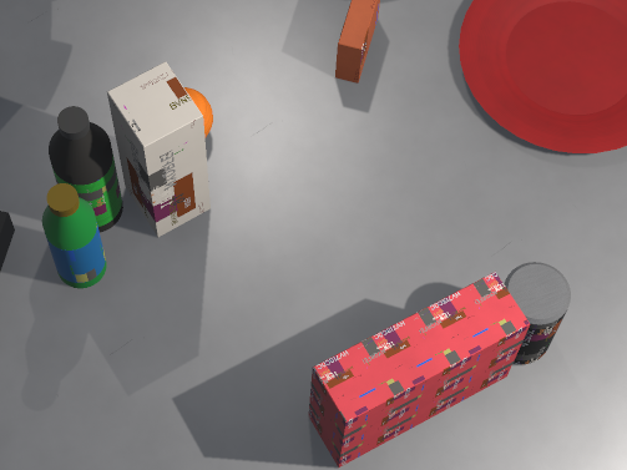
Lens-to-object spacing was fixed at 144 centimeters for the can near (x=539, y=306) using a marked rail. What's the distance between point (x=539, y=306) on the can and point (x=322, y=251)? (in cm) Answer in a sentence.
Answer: I get 26 centimeters.
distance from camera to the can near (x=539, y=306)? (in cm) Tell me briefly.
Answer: 144 centimeters from the camera.
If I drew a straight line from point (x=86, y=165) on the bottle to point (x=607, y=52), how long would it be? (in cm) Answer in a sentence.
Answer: It comes to 62 centimeters.
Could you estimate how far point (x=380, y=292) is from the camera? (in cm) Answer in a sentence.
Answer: That's 157 centimeters.
